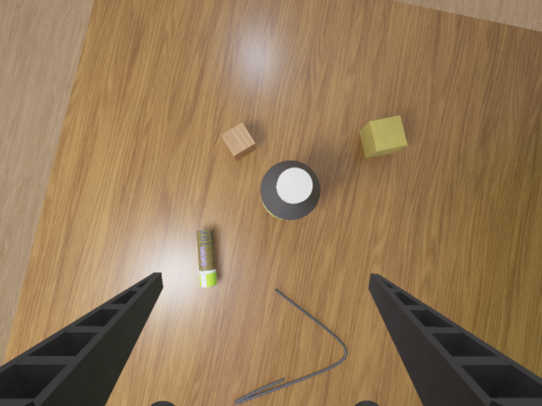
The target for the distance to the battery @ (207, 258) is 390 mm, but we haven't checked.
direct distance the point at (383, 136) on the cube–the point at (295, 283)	215 mm
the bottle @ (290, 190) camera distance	220 mm
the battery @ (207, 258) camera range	320 mm
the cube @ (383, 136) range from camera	315 mm
